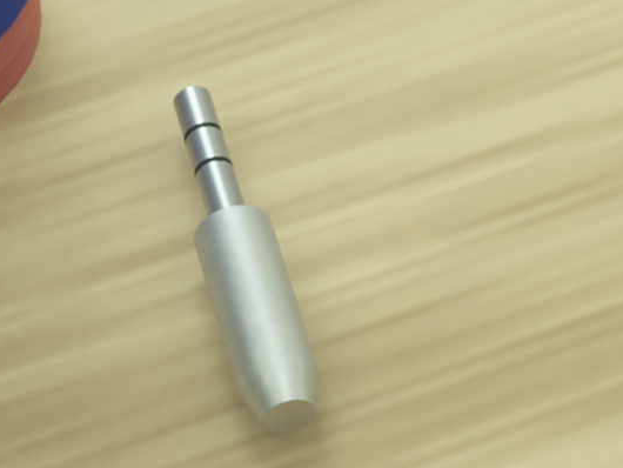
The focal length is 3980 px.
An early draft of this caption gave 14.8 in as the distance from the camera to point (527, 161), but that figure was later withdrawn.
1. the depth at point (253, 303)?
About 24.5 in
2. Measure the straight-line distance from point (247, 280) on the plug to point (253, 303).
About 0.2 in
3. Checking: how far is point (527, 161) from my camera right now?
About 25.9 in
